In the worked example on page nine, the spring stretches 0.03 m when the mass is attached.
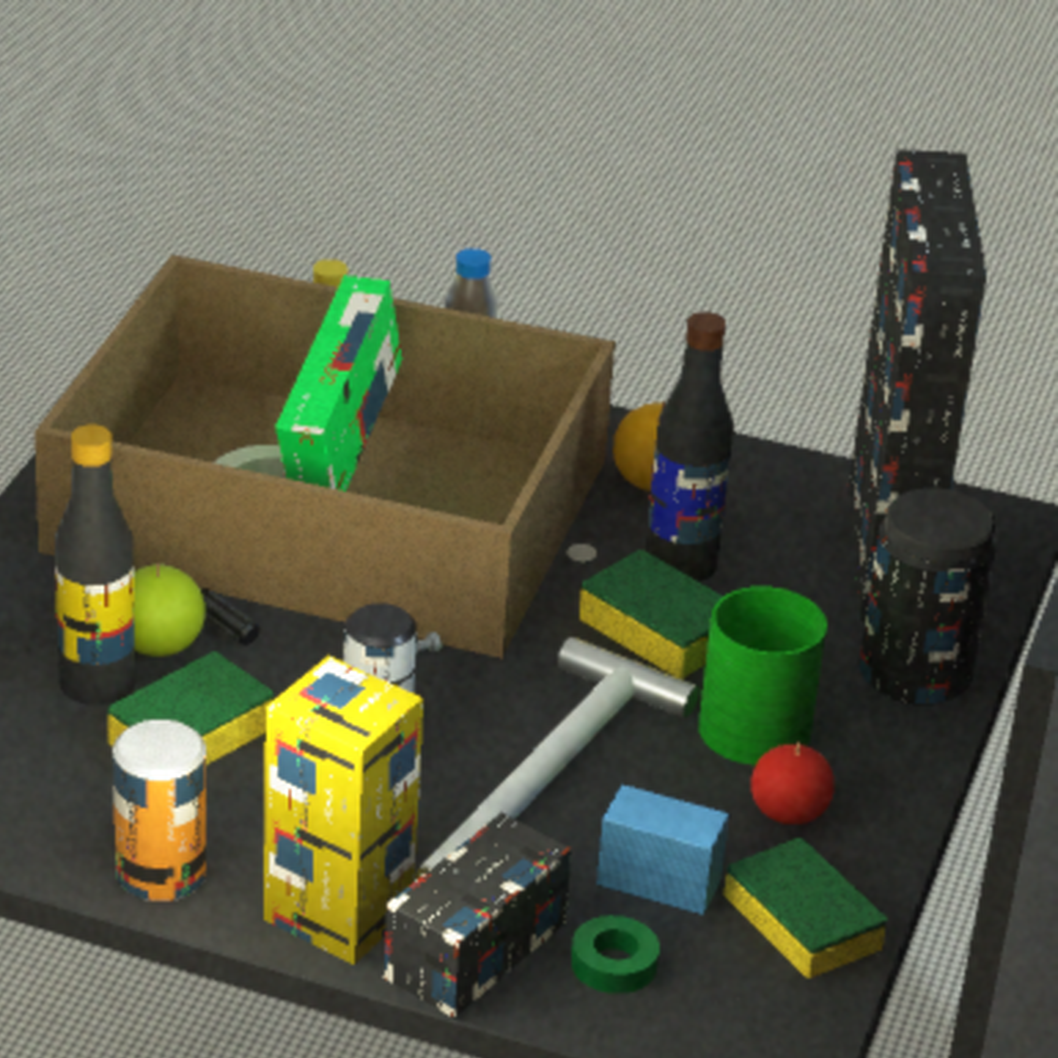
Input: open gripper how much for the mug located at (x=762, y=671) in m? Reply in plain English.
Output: roughly 0.08 m
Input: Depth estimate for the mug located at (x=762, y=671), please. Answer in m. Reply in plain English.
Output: It's about 2.42 m away.
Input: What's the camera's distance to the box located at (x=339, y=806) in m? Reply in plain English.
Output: Estimated at 2.23 m.
